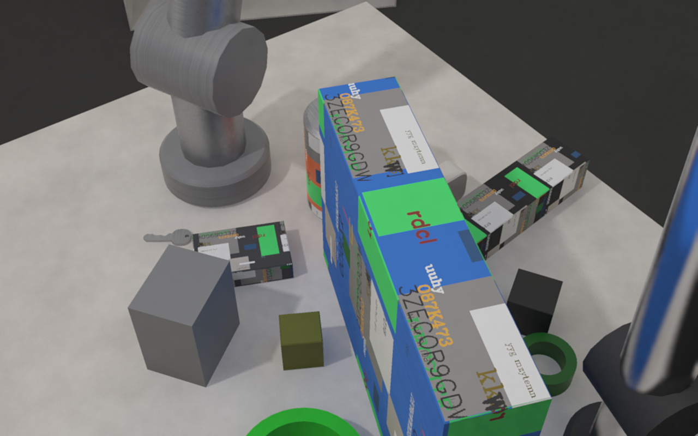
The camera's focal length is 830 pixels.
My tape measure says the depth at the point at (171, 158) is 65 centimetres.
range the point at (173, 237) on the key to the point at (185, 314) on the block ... 14 centimetres
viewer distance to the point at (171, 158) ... 65 centimetres
